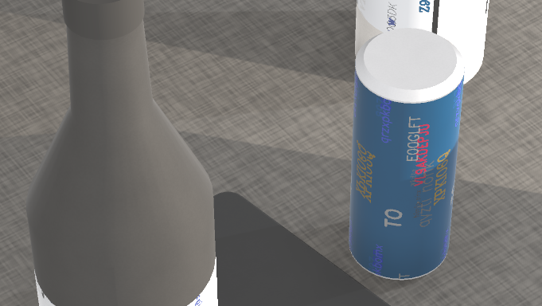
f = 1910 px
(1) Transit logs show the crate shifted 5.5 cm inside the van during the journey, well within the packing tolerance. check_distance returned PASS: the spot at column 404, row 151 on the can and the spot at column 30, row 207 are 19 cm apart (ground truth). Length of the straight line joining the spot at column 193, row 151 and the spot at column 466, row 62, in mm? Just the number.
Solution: 140
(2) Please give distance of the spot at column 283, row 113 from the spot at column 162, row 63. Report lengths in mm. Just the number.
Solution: 70
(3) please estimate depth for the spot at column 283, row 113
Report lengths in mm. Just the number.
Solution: 918
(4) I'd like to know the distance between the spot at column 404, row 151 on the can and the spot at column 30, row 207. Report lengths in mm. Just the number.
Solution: 190
